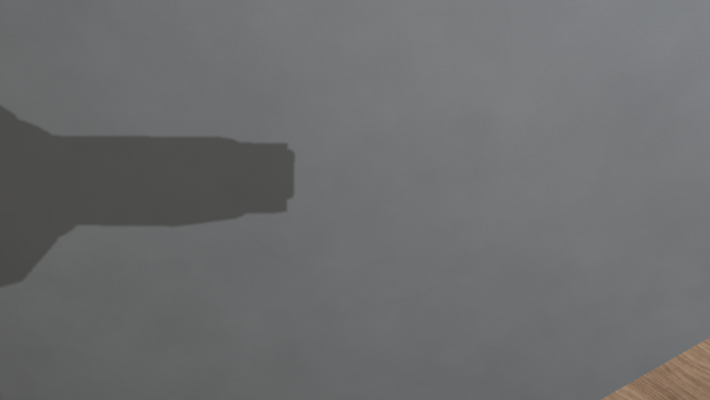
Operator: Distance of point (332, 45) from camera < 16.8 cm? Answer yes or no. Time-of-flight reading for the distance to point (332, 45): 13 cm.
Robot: yes
